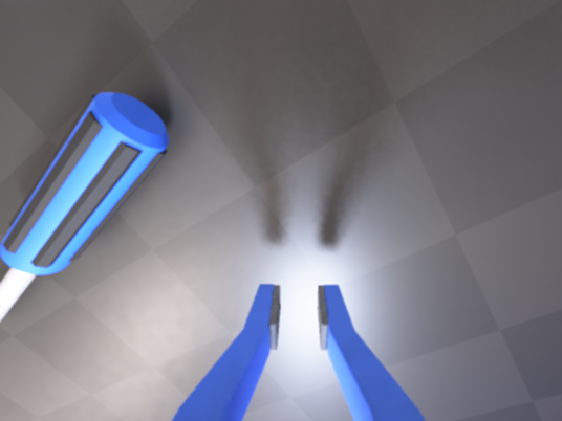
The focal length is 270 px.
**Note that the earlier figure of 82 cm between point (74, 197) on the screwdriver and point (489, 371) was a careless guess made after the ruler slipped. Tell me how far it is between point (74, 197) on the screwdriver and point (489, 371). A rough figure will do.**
19 cm

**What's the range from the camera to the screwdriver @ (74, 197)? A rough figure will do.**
9 cm

